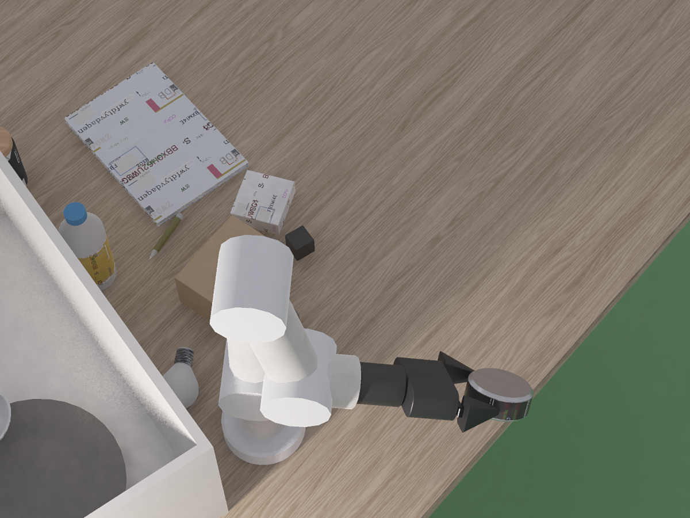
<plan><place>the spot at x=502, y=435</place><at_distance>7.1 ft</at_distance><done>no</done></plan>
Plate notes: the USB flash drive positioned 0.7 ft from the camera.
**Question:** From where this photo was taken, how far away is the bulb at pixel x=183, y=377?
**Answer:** Roughly 6.5 ft from the viewpoint.

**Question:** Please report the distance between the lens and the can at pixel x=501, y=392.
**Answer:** Estimated at 6 ft.

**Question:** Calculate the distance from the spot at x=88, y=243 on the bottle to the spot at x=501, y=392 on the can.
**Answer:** The distance is about 2 ft.

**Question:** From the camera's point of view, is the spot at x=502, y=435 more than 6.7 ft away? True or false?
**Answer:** True.

